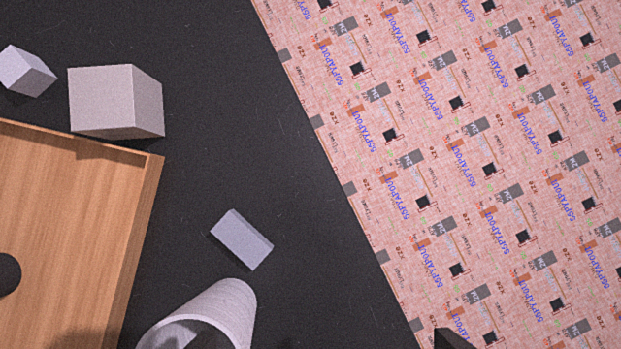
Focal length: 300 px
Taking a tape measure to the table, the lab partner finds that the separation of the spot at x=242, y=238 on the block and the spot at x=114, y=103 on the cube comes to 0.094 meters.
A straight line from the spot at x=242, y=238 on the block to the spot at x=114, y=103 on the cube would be 0.094 meters long.
